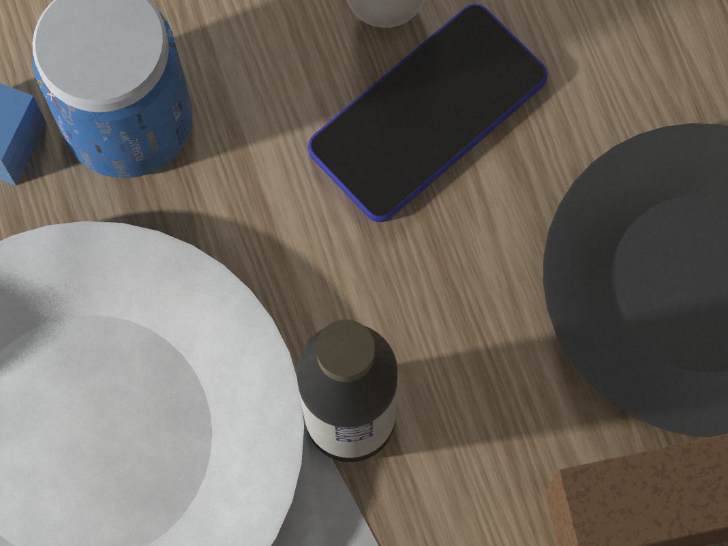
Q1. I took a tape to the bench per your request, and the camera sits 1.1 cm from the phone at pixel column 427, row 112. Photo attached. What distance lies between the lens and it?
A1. About 1.109 m, going by the photo. Is 1.1 cm a typo?

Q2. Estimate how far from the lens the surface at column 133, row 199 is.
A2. 1.102 m, roughly.

